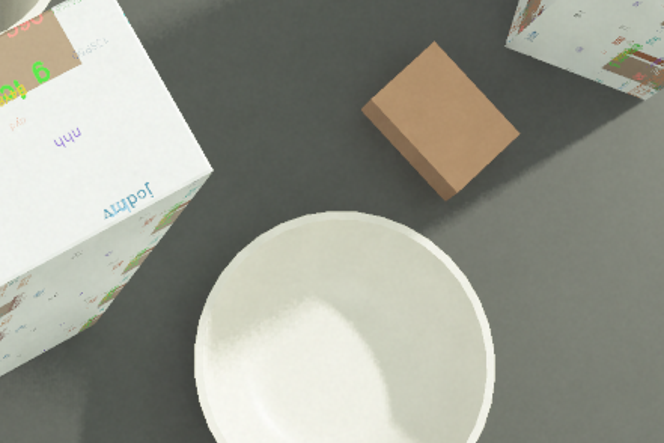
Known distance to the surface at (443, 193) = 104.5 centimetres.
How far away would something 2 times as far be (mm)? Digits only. 2090
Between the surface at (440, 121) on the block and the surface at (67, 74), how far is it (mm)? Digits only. 405
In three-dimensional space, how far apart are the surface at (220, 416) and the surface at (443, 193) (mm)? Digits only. 157
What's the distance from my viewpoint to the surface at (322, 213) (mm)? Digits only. 997
